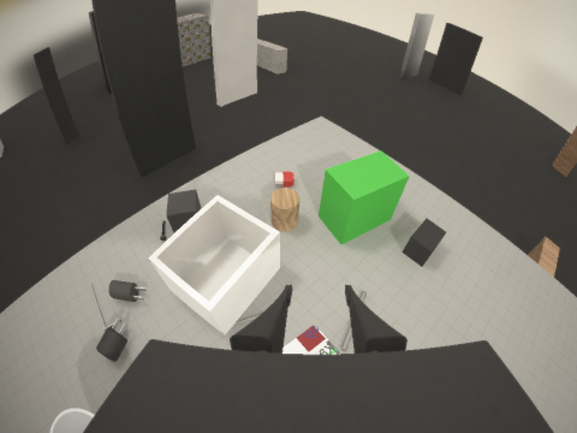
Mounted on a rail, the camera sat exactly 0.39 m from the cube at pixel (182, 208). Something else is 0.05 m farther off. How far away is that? That comes to 0.44 m.
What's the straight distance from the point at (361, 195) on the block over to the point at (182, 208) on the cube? I get 0.242 m.
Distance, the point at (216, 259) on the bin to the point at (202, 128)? Straight line: 1.742 m.
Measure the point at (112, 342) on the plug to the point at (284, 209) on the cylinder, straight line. Straight line: 0.278 m.
